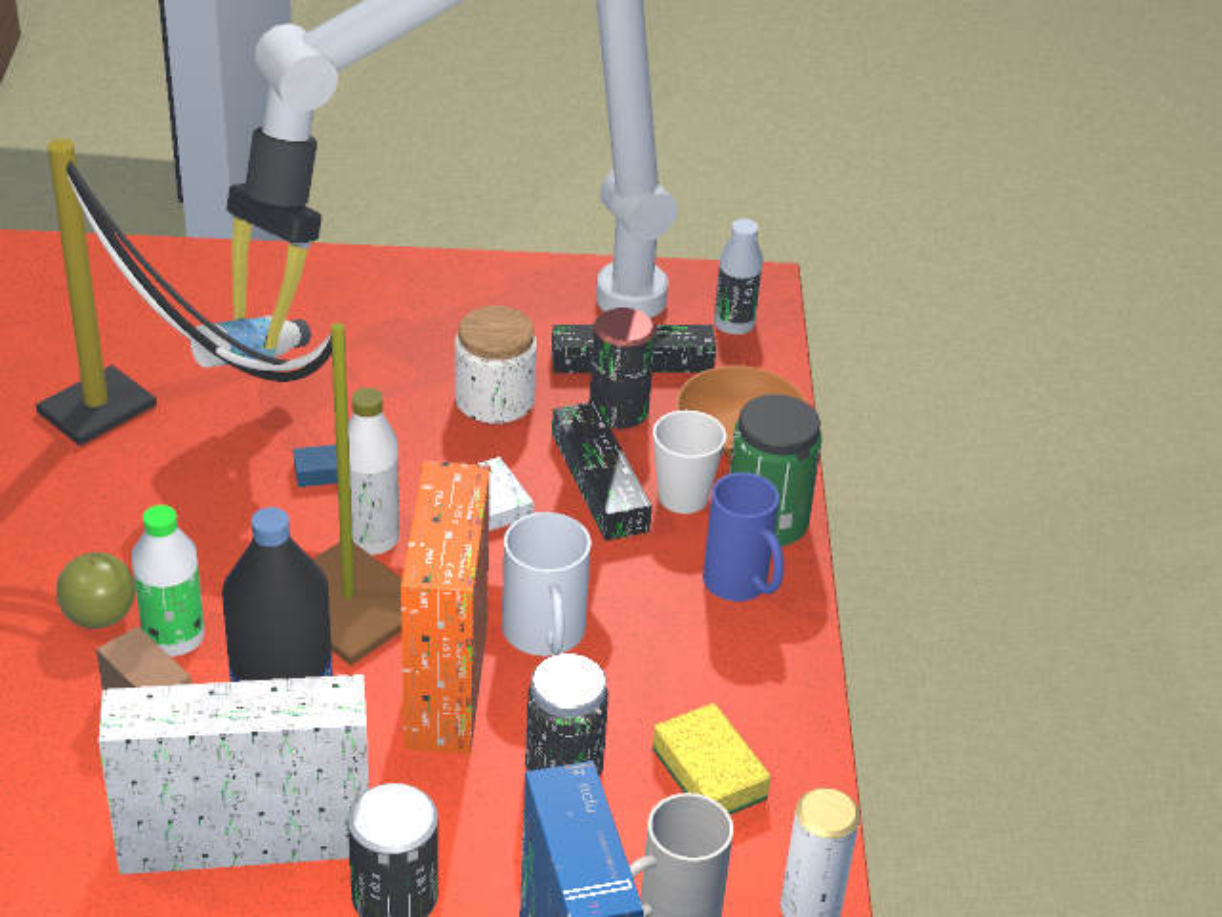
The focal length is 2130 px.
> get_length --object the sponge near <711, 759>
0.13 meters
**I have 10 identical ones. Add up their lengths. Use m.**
1.3 meters

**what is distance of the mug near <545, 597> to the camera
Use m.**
2.46 meters

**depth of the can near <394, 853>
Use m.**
2.13 meters

